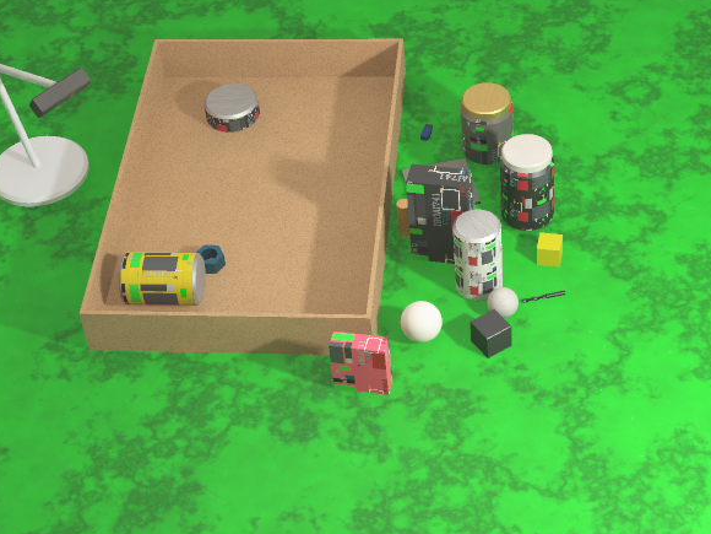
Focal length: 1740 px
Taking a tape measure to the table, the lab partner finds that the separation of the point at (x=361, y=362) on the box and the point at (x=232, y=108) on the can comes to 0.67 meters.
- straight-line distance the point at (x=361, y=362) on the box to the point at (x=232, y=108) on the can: 0.67 meters.
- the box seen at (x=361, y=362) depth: 2.58 meters.
